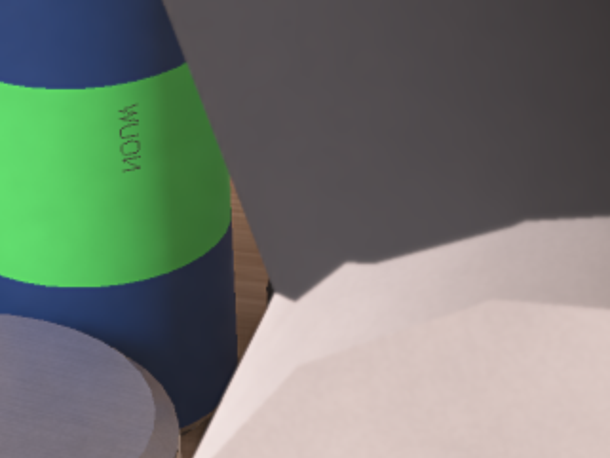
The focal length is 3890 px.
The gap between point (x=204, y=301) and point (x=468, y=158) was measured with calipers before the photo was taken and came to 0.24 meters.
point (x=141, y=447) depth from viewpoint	0.51 meters.
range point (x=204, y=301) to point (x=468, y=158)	0.24 meters.
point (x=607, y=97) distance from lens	0.31 meters.
